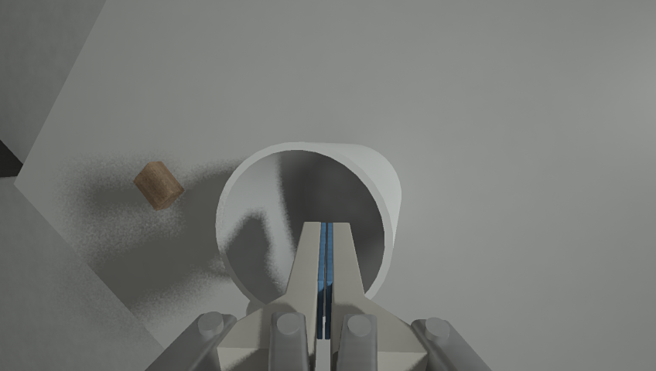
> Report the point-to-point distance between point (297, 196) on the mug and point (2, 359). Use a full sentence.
Between point (297, 196) on the mug and point (2, 359), the distance is 2731 millimeters.
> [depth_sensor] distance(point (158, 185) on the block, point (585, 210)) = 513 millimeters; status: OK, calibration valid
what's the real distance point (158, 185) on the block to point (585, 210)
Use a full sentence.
As the crow flies, point (158, 185) on the block to point (585, 210) is 513 millimeters.
